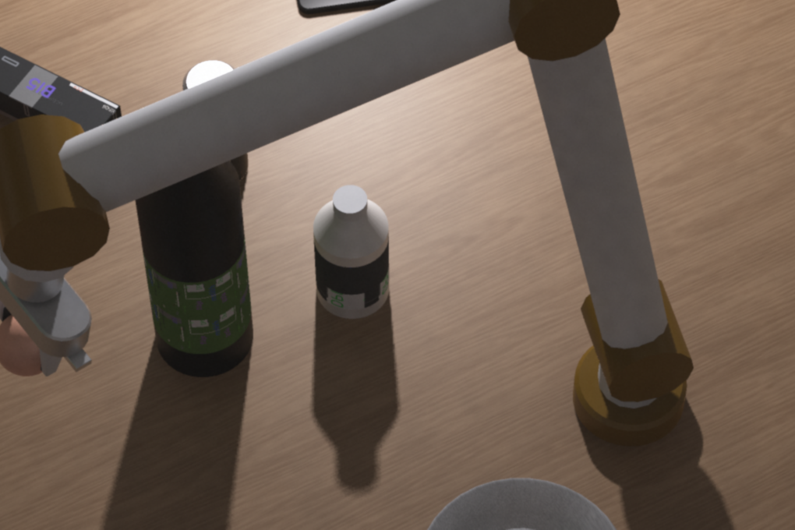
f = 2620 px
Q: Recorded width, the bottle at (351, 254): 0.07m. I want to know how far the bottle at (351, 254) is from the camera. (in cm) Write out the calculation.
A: Real size ≈ 7.0 cm (your figure)
Edges: (314, 251), (388, 251)
Size in pixels = 388 − 314 = 74 px
Distance = focal length × real size ÷ size in pixels = 2620 × 7.0 ÷ 74 = 247.8 cm
